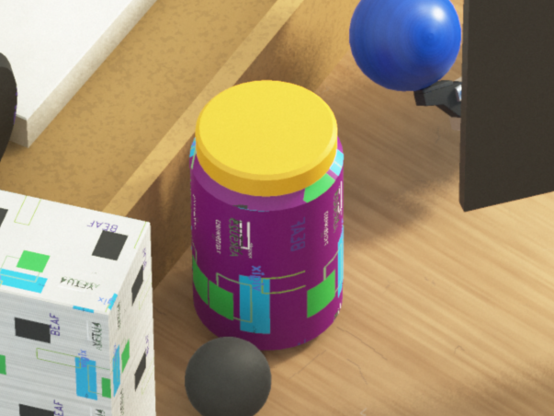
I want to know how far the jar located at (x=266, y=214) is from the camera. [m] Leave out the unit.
2.86
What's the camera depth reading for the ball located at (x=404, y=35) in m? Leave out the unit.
2.93
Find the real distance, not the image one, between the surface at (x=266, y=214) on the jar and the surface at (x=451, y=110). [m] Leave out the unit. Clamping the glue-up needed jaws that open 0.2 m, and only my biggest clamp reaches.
0.15
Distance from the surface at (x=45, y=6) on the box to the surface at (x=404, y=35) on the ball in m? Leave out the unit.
0.24
